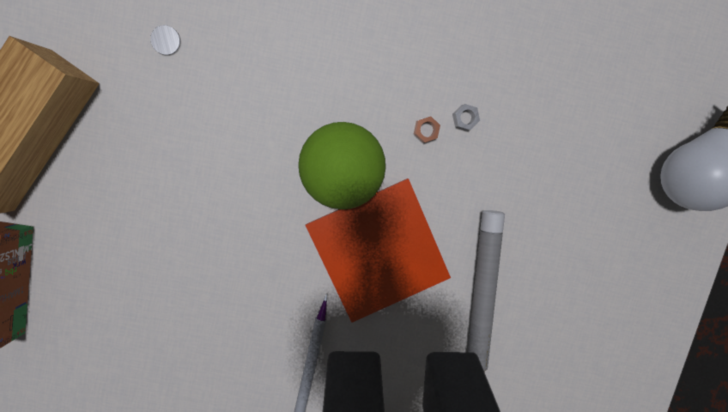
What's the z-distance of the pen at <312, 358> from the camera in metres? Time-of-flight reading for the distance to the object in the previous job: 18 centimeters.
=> about 0.32 m
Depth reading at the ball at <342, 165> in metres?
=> about 0.253 m
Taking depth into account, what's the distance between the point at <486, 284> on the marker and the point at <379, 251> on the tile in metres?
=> about 0.082 m
